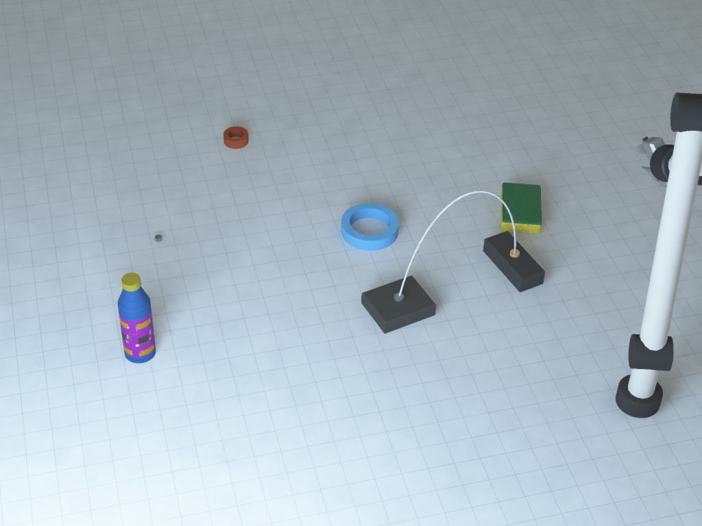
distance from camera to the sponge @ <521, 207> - 7.9 ft
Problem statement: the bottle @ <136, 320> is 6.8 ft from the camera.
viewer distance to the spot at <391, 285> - 7.4 ft
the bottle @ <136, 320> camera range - 6.8 ft
